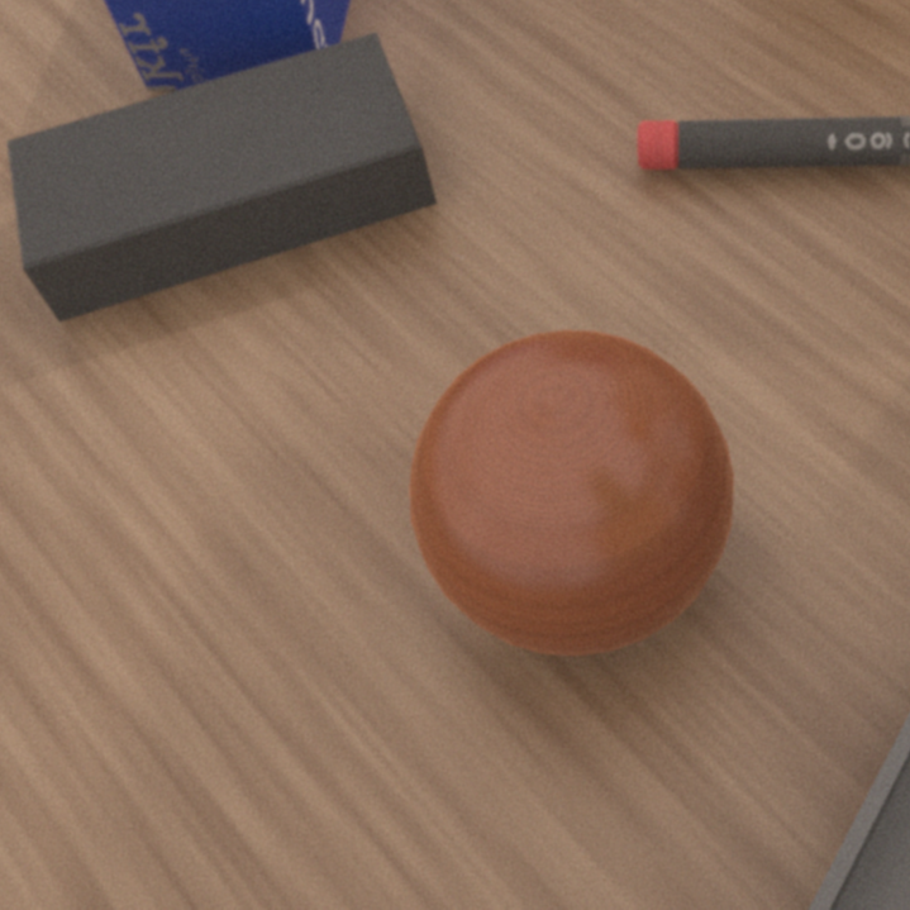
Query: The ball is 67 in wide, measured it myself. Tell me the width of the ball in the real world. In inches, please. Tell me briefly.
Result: Roughly 2.1 in. The 67 in figure must have the wrong number or unit.
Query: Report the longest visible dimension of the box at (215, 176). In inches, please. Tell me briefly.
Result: 3.5 in.
